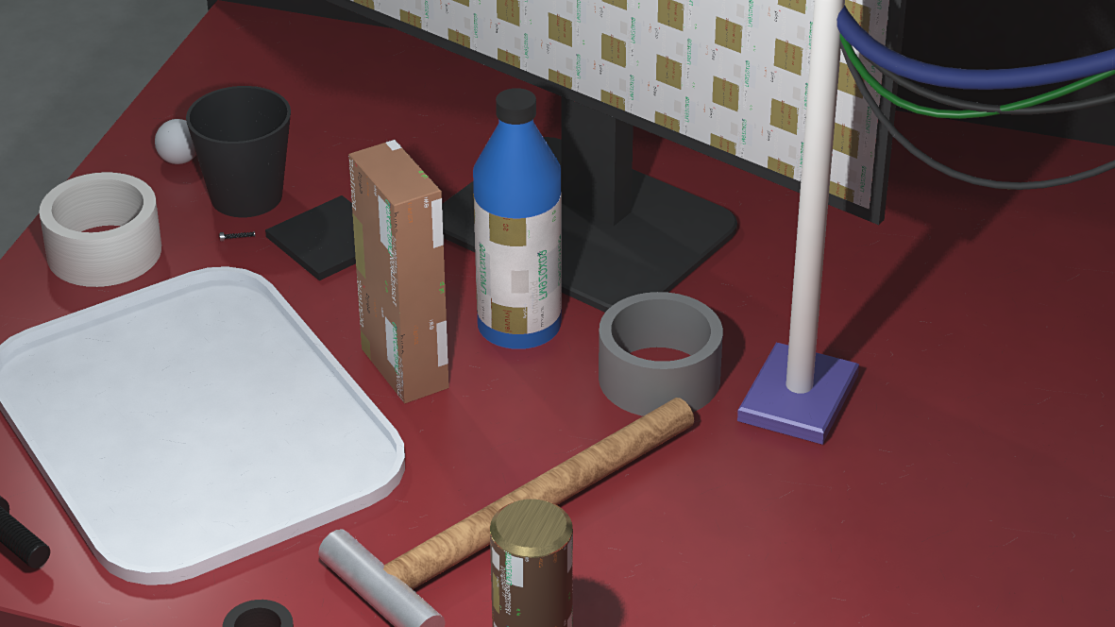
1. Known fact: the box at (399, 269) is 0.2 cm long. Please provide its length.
0.2 cm can't be right. It looks like about 0.2 metres.
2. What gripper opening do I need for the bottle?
Just about 0.07 metres.
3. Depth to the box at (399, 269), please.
Estimated at 1.72 metres.
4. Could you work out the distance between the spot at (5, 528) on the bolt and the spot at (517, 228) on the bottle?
About 0.44 metres.
